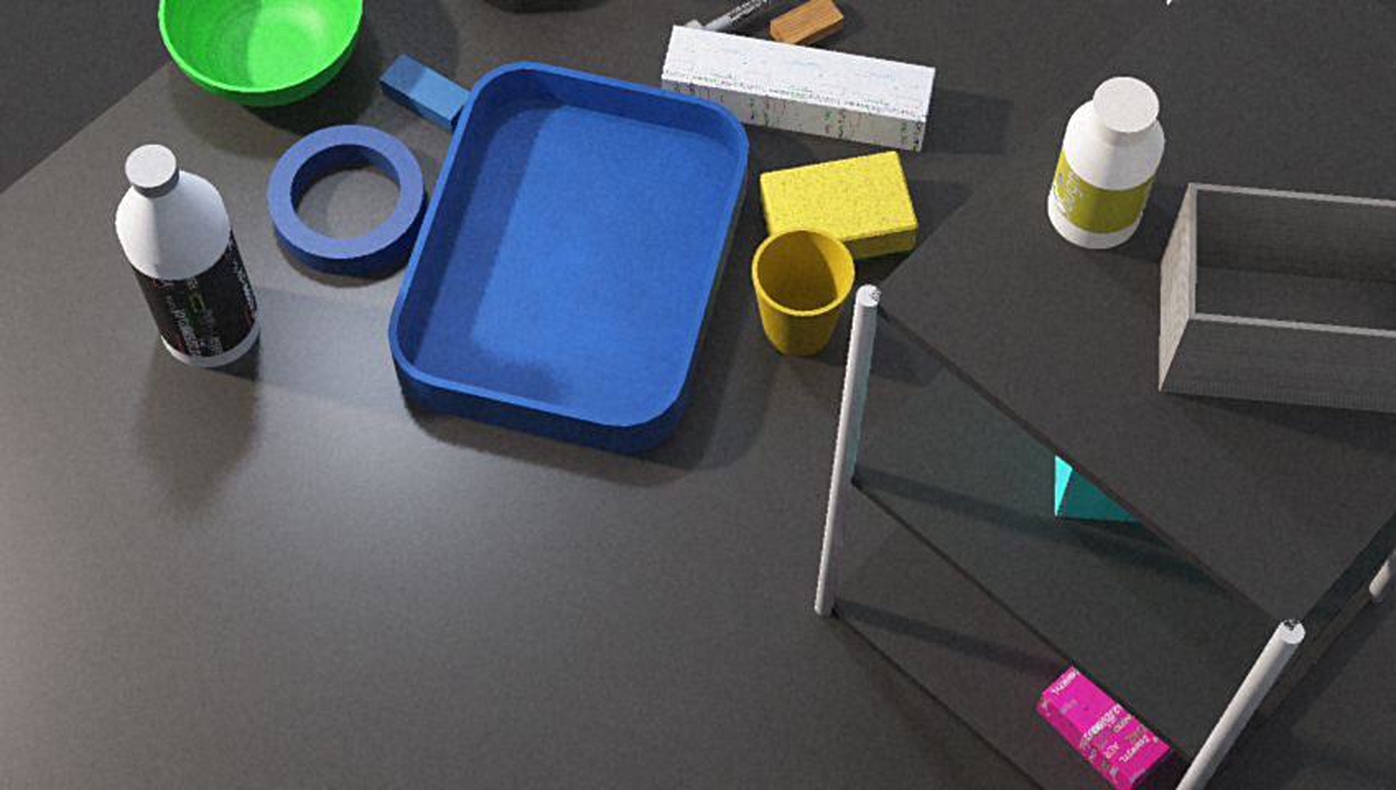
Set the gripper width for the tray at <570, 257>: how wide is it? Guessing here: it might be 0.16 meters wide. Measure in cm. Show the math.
Depth ≈ 159.7 cm
Edge pixels: (427, 214), (714, 295)
Size in pixels = √((714 − 427)² + (295 − 214)²) = 298 px
Focal length ≈ 2380 px
Real size = depth × size in pixels ÷ focal length = 159.7 × 298 ÷ 2380 = 20.0 cm
